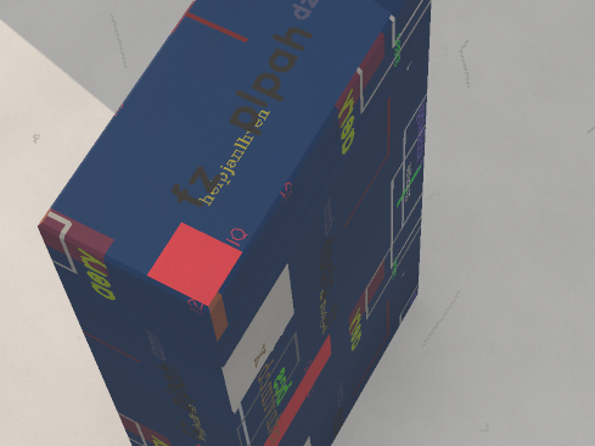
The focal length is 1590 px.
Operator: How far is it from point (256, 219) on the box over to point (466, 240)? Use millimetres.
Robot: 189 mm.
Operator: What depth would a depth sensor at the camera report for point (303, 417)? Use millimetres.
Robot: 399 mm.
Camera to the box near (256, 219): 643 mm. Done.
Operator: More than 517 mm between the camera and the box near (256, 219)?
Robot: Yep.
